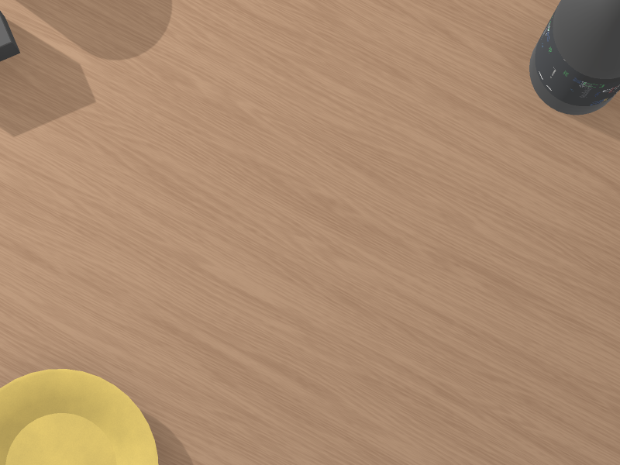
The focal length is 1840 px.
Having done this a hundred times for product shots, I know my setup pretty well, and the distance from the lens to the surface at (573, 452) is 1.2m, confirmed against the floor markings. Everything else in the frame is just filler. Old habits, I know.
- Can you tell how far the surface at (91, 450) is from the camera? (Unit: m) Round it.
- 1.2m.
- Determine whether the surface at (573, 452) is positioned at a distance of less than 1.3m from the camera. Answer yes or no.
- Yes.
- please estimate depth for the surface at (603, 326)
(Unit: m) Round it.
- 1.2m.
